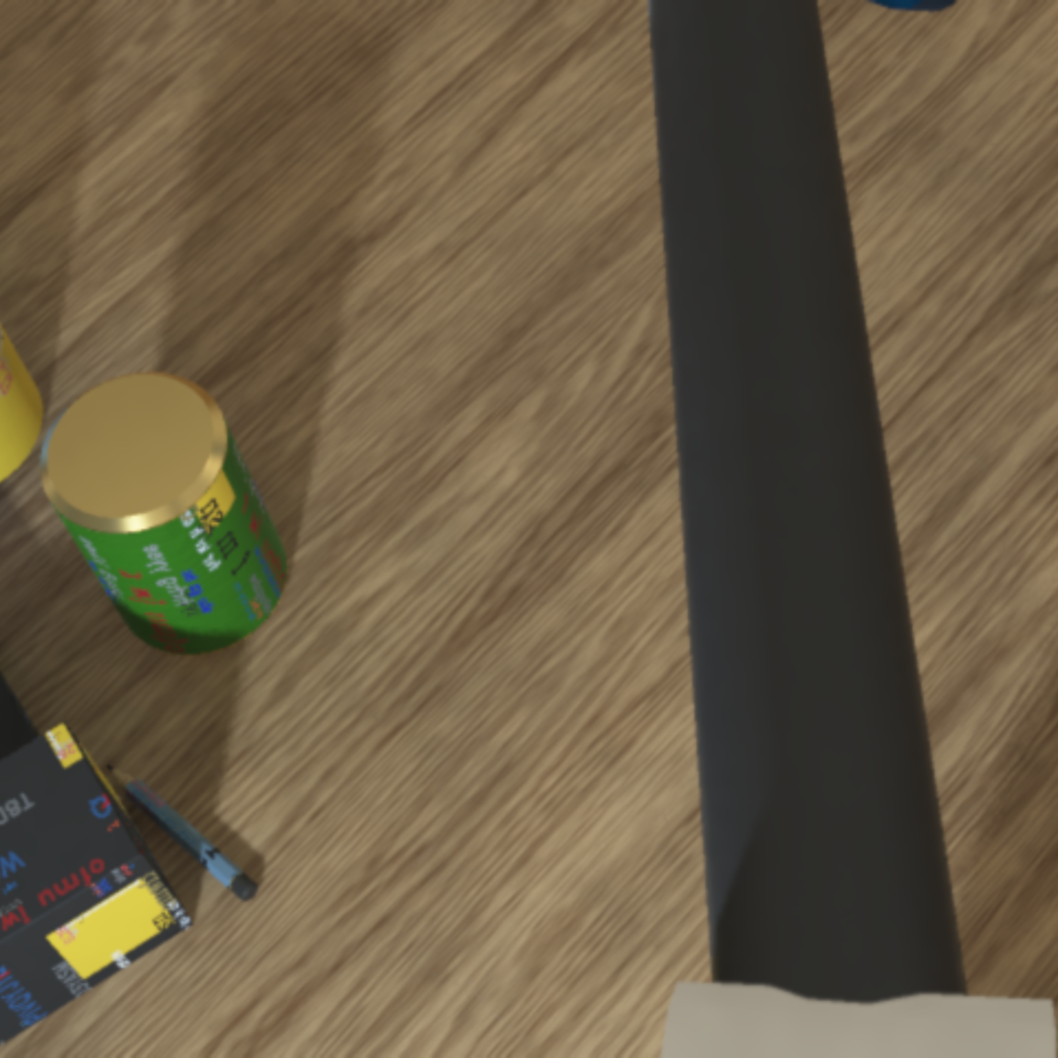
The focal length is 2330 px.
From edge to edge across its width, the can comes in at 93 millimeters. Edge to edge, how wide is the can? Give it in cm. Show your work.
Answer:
Real span ≈ 9.3 cm (as stated)
No estimate is needed, so the answer is 9.3 cm.
